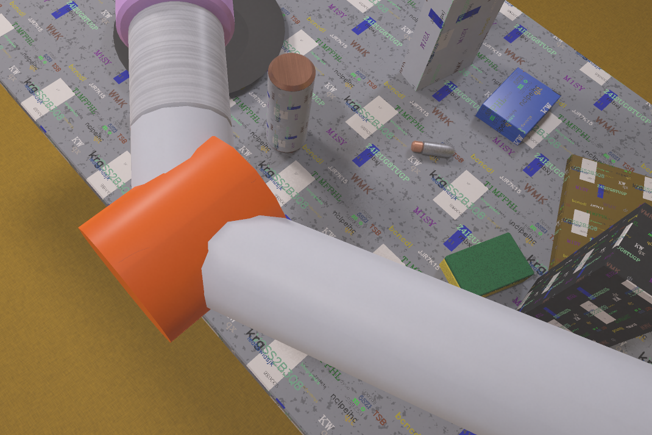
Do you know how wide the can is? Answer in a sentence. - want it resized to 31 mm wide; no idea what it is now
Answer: The physical width of the can comes out to 50 mm.
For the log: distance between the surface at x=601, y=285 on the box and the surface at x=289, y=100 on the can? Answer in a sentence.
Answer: Taking depth into account, the surface at x=601, y=285 on the box and the surface at x=289, y=100 on the can are 355 mm apart.
